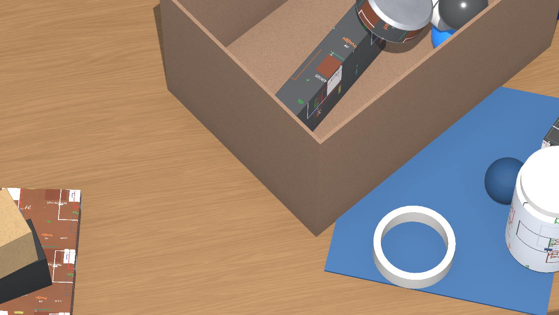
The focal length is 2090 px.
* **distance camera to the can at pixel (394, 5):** 8ft.
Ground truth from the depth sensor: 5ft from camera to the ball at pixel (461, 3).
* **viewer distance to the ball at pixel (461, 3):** 5ft.
